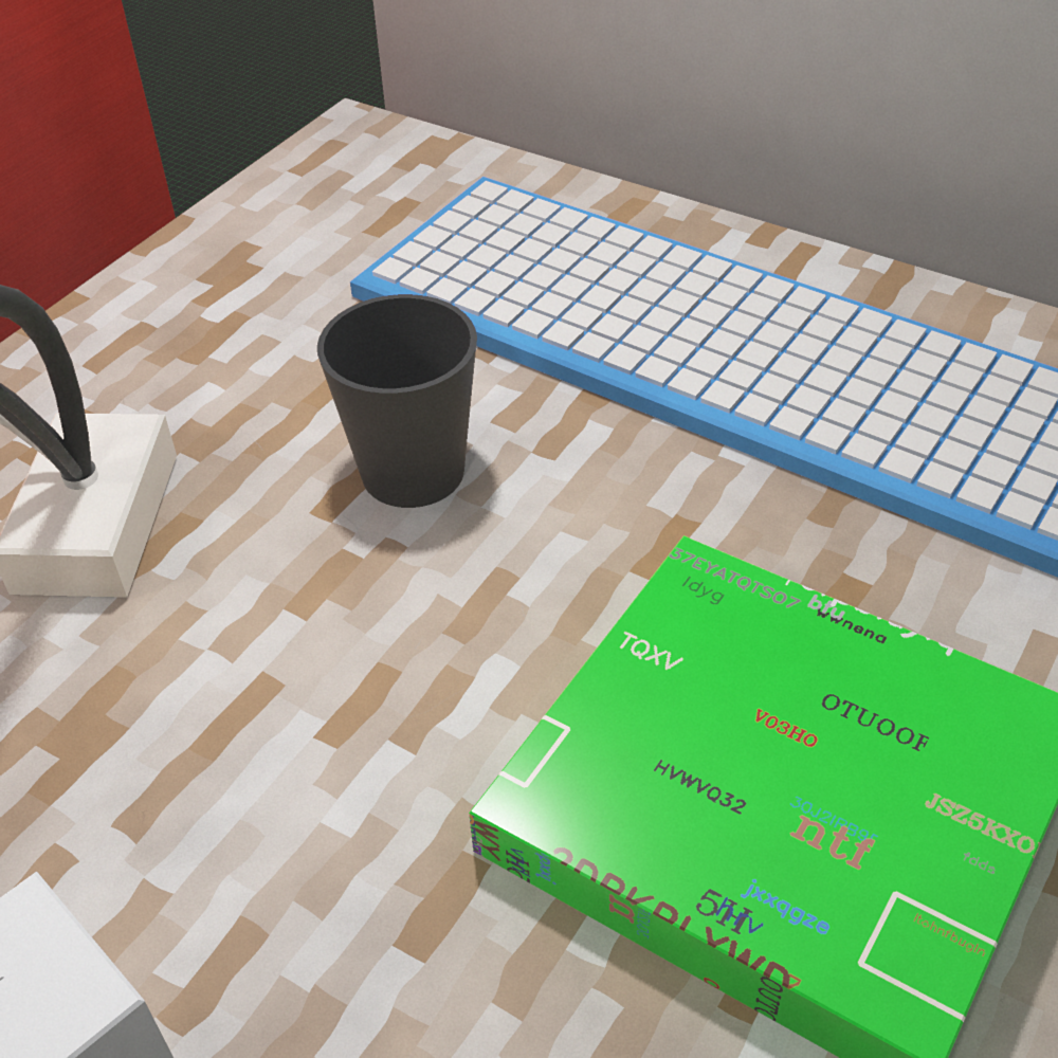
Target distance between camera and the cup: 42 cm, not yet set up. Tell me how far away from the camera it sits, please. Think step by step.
Physical size ≈ 6.3 cm
Endpoints: (332, 393), (470, 406)
Size in pixels = √((470 - 332)² + (406 - 393)²) = 139 px
Focal length ≈ 1350 px
Distance = focal length × physical size / size in pixels = 1350 × 6.3 / 139 = 61.2 cm
